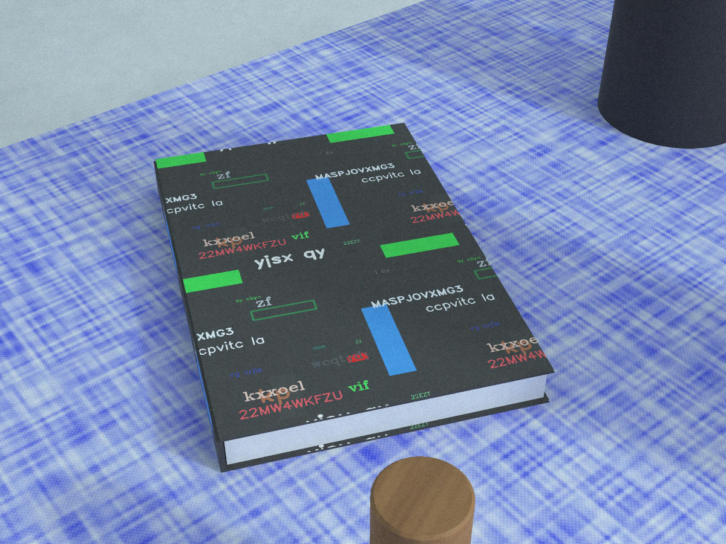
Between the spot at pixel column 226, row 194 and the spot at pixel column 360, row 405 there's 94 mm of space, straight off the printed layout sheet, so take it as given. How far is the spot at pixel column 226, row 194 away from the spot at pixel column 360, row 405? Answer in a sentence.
The distance from the spot at pixel column 226, row 194 to the spot at pixel column 360, row 405 is 94 mm.
